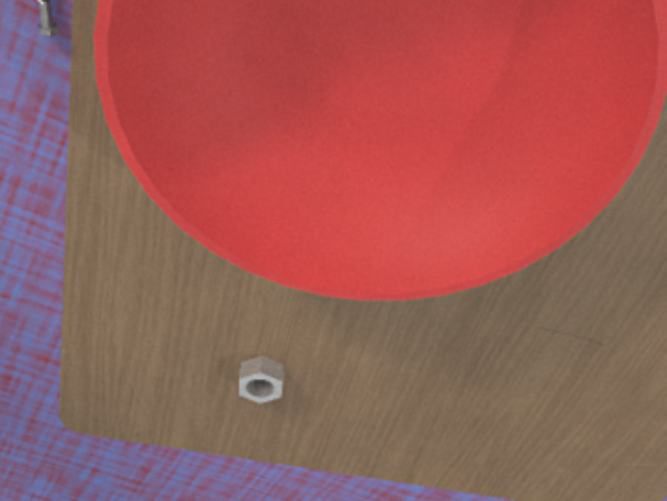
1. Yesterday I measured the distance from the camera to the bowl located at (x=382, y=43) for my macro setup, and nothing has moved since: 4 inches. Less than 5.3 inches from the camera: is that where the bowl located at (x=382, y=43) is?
Yes.
